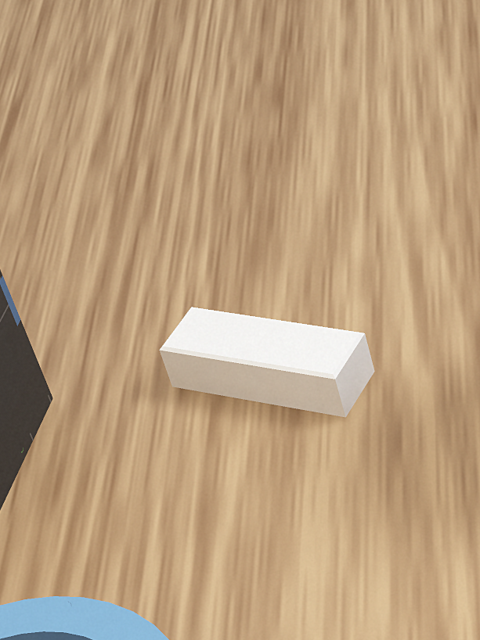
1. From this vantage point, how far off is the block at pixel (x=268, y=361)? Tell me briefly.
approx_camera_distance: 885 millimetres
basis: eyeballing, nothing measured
Around 638 millimetres.
